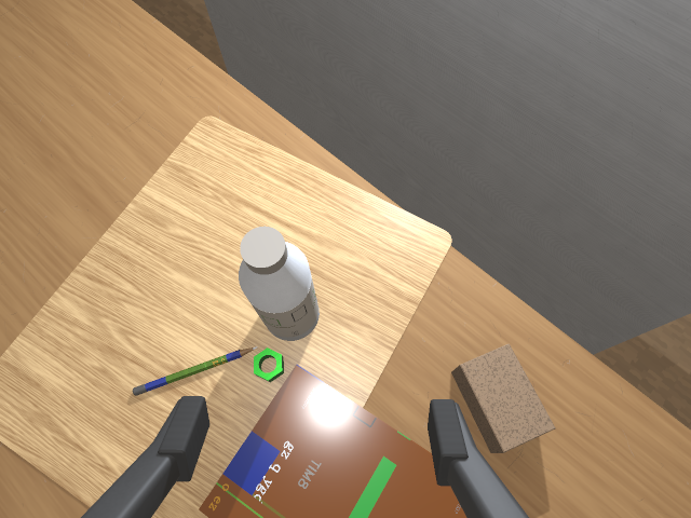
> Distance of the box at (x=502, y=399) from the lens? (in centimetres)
39.5
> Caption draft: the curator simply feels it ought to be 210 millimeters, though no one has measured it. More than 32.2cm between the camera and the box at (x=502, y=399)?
yes
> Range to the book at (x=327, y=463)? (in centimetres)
40.4
